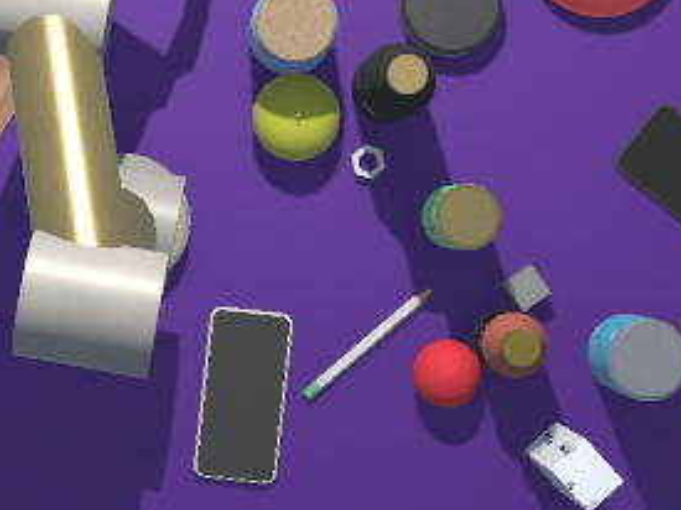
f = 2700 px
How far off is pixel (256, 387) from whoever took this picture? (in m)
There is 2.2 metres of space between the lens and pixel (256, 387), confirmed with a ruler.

2.2 metres

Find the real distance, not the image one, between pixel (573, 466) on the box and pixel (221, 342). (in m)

roughly 0.32 metres

